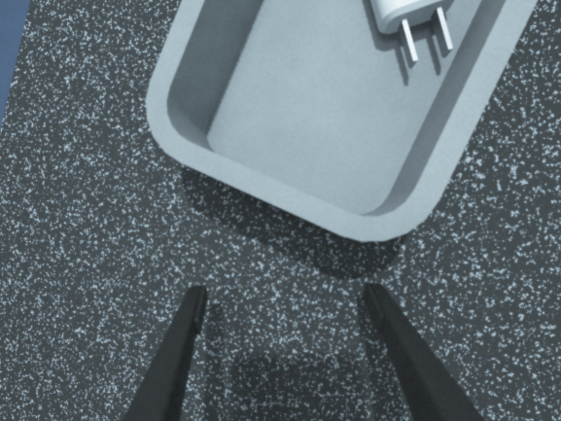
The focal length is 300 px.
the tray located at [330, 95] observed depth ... 13.2cm.
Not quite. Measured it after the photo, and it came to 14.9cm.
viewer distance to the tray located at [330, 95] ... 14.9cm.
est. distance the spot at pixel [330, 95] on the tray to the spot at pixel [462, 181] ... 7.4cm.
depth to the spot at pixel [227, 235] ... 16cm.
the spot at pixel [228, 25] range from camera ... 13.8cm.
